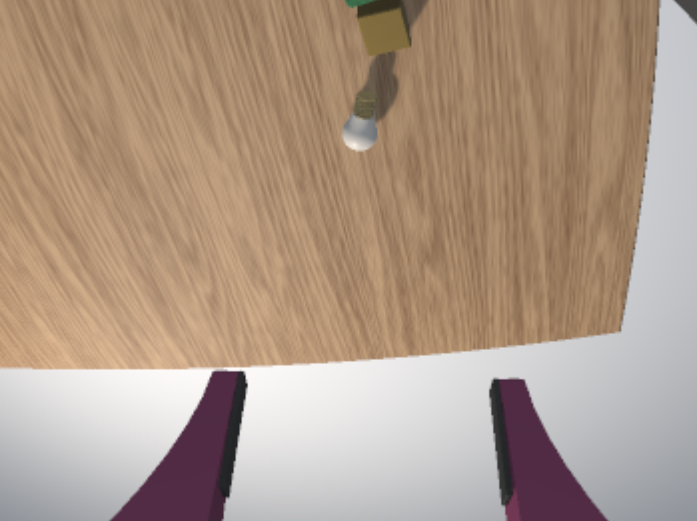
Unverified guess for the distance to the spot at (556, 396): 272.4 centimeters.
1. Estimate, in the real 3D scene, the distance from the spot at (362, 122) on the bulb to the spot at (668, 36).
It comes to 117.3 centimeters.
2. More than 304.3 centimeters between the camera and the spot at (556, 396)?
no
